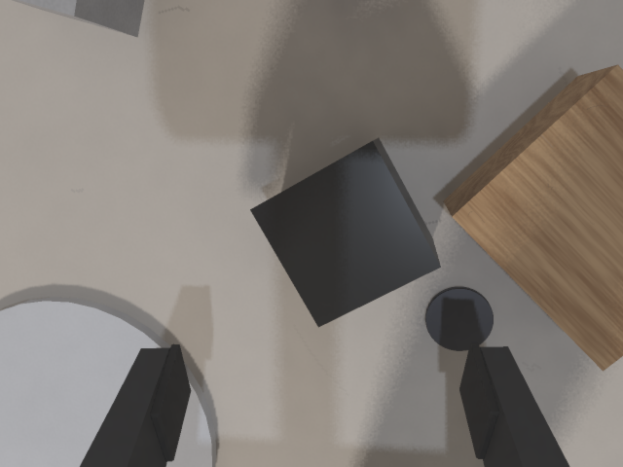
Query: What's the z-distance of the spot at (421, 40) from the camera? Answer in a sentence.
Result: It's about 14.3 centimetres away.
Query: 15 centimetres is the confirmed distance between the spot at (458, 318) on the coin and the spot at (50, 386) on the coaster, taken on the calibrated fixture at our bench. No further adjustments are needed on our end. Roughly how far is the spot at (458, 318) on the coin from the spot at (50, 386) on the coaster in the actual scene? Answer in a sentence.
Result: I get 15 centimetres.
